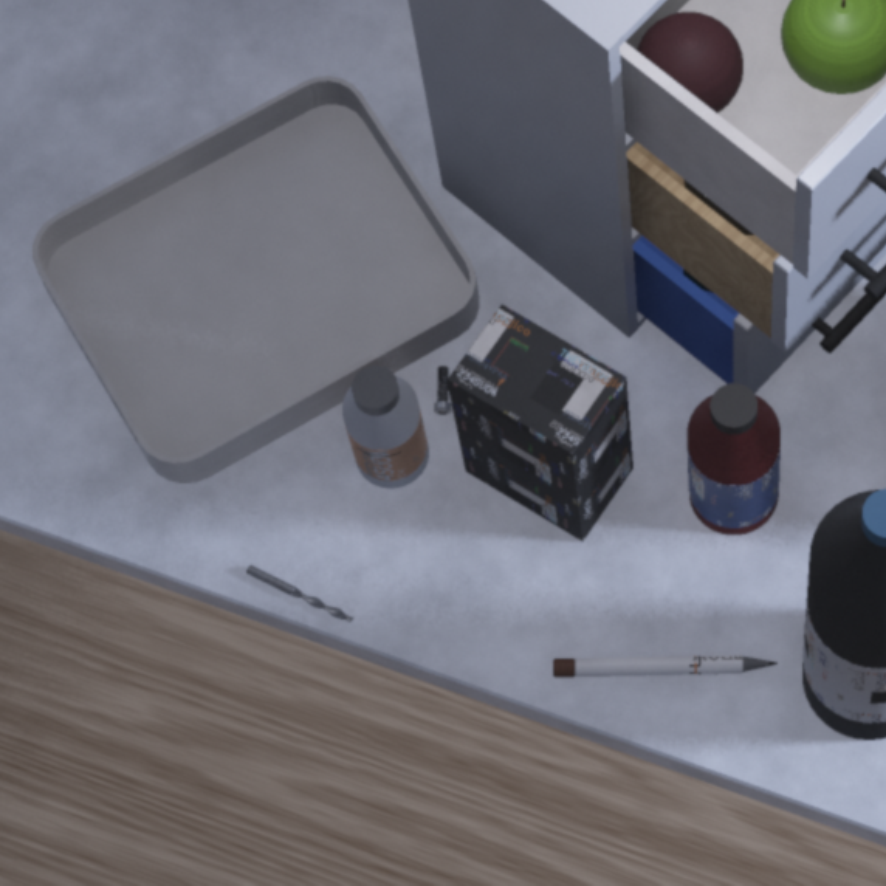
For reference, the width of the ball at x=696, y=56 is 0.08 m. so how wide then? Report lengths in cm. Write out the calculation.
Real size = 8.0 cm (from the question)
There's nothing to calculate: the width is 8.0 cm.
